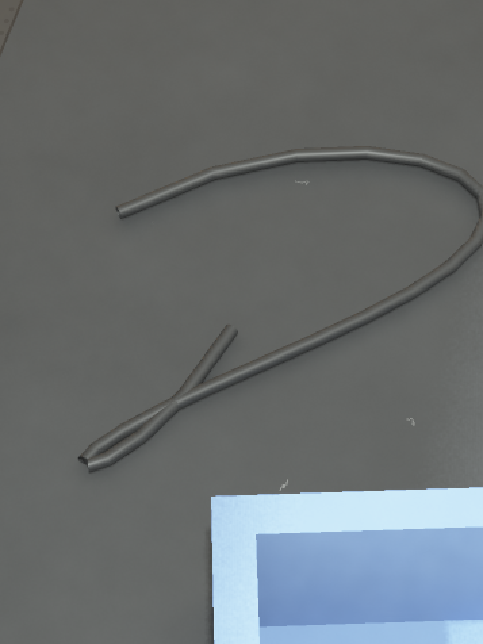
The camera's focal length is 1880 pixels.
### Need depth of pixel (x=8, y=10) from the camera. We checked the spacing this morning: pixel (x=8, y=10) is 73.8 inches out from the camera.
73.8 inches

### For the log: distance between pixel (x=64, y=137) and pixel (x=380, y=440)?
about 7.4 inches

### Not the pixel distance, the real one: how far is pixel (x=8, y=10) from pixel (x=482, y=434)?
about 50.1 inches

